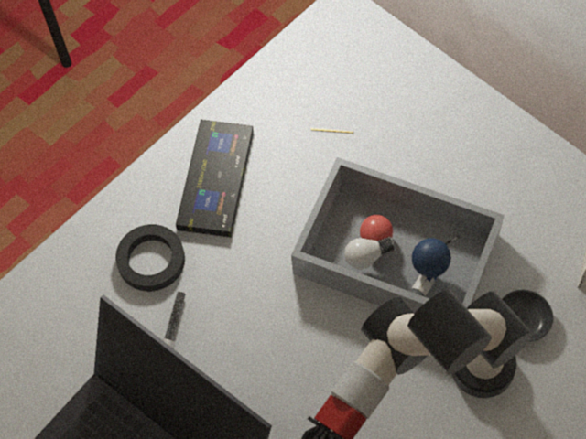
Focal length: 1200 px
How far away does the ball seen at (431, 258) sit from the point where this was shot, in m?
1.93 meters
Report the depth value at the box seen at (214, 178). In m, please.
2.09 meters
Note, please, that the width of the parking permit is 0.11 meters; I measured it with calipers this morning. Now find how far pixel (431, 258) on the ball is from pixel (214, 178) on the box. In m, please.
0.42 meters
